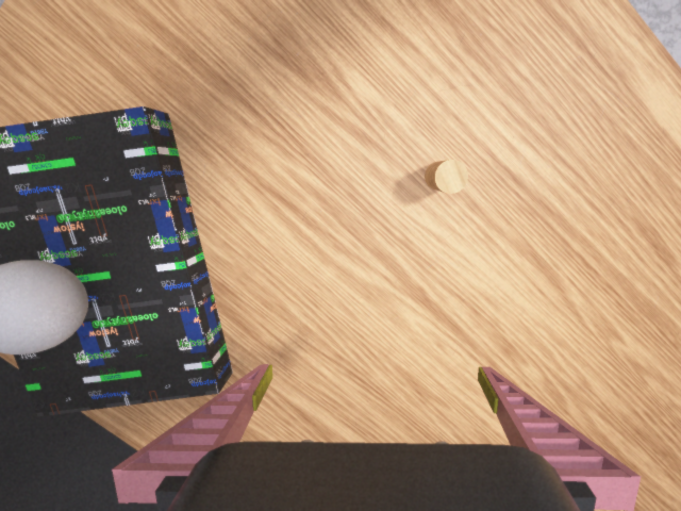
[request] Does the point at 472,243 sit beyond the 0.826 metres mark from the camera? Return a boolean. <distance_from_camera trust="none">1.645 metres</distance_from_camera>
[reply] False
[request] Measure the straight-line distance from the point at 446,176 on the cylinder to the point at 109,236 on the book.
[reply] Around 0.264 metres
